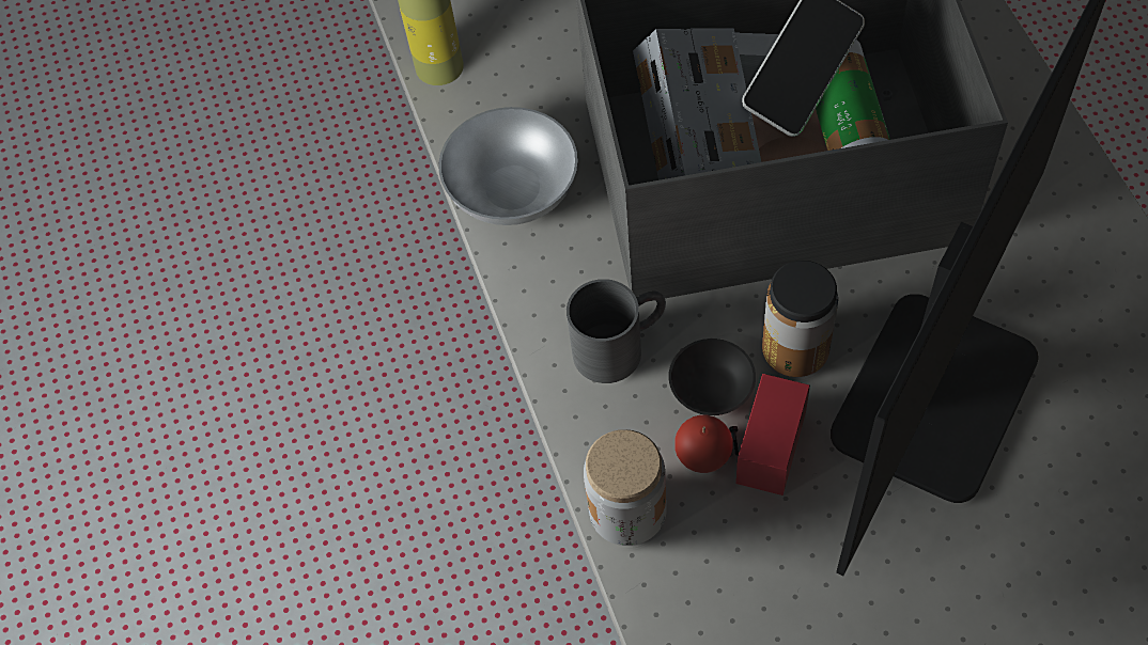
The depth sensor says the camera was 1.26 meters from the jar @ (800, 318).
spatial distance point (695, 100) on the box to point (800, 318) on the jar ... 0.22 meters
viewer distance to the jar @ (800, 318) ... 1.26 meters
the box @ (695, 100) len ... 0.13 meters
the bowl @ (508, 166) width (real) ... 0.14 meters
